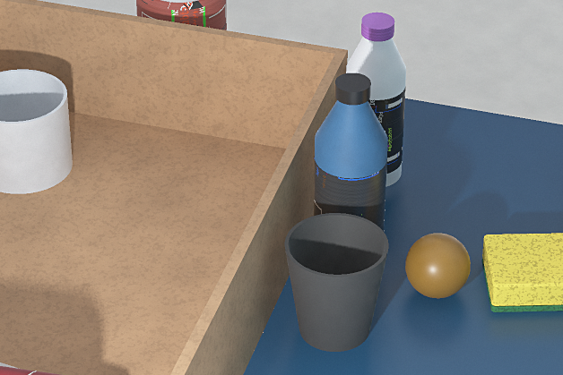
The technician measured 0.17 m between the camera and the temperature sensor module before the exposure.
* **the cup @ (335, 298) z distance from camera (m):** 1.5
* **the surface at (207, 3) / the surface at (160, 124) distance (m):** 0.13
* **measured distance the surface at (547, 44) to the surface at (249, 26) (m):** 0.51
